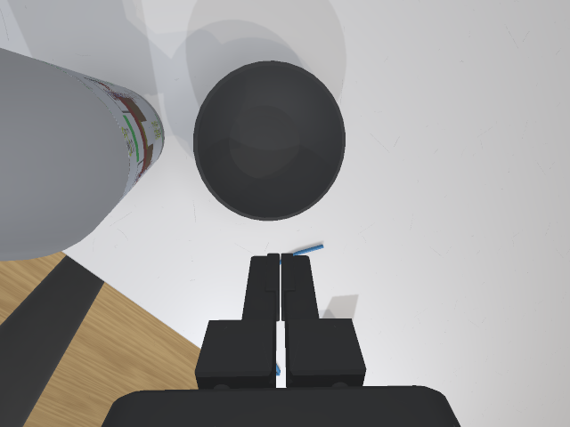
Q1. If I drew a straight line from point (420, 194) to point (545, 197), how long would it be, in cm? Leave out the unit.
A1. 21

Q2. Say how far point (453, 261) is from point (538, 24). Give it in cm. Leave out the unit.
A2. 28

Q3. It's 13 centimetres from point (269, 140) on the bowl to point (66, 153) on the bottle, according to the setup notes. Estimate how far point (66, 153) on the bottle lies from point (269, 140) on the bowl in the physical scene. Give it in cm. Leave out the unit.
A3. 13

